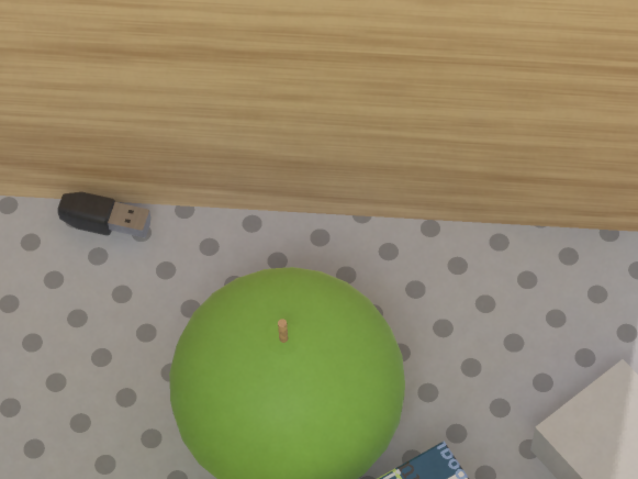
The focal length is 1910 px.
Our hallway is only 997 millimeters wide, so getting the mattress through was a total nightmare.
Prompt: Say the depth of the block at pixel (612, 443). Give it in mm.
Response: 569 millimeters

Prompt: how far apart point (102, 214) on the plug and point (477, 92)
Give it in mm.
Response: 136 millimeters

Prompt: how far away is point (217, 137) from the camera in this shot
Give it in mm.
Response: 590 millimeters

